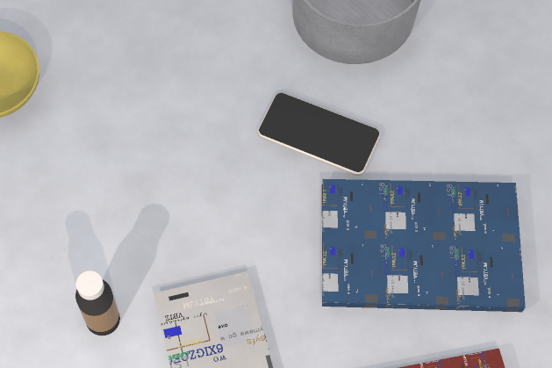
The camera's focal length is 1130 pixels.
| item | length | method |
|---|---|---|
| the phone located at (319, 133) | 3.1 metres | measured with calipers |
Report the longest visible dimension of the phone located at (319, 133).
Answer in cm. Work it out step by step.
3.1 metres can't be right, so I'll go by the picture.
Depth ≈ 145.6 cm
Edge pixels: (266, 112), (372, 154)
Size in pixels = √((372 - 266)² + (154 - 112)²) = 114 px
Actual size = depth · size in pixels / focal length = 145.6 · 114 / 1130 = 14.7 cm
